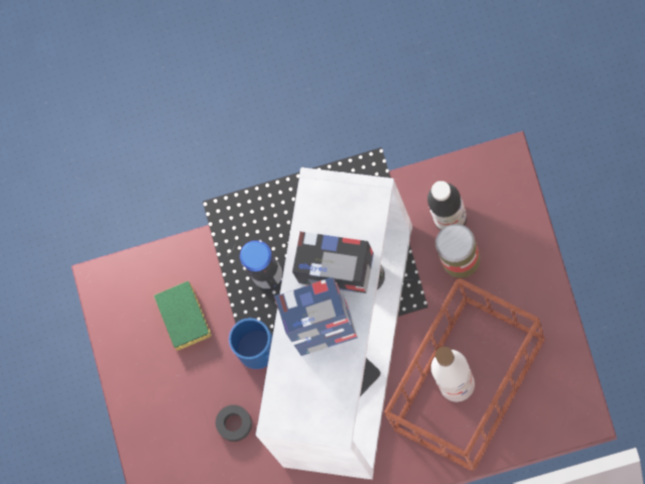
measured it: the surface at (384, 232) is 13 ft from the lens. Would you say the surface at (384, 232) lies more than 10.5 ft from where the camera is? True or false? true
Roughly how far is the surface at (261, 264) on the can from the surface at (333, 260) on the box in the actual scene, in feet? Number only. 0.8
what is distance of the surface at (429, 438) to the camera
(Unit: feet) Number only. 13.2
